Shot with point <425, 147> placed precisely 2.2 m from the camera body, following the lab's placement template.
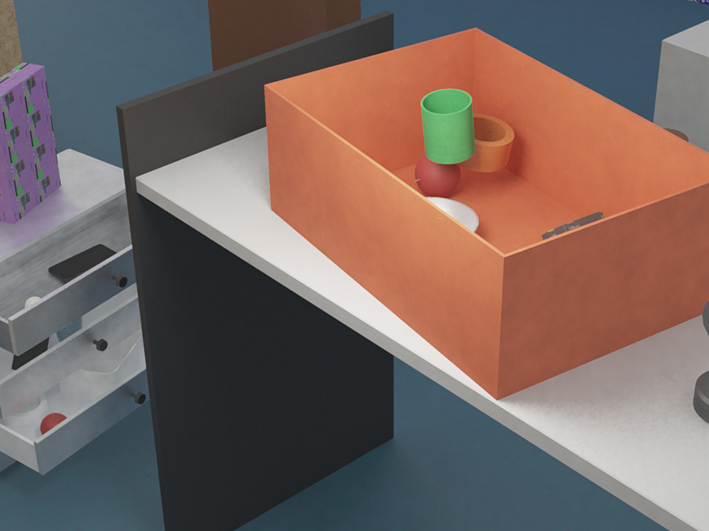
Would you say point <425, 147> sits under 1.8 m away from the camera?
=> no
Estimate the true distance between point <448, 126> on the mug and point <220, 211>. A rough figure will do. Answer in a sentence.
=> I get 0.4 m.
